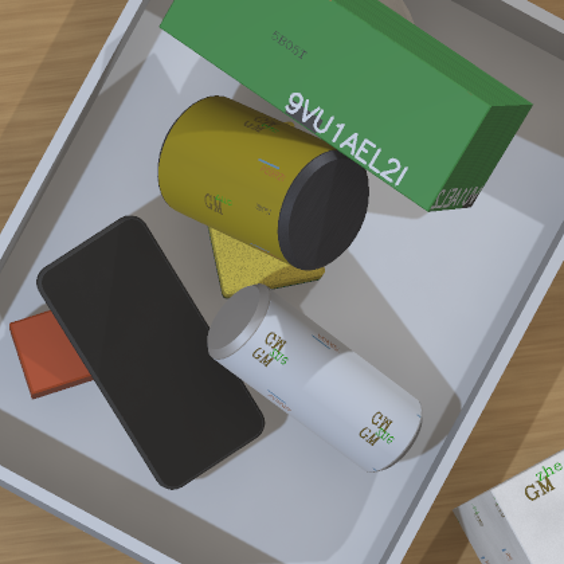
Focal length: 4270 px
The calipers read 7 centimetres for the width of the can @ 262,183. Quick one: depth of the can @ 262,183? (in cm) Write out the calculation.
Physical size = 7.0 cm (as stated)
Edges: (236, 238), (290, 125)
Apparent size = sqrt((290 - 236)^2 + (238 - 125)^2) = 125 px
Distance = focal length * physical size / apparent size = 4270 * 7.0 / 125 = 239.1 cm
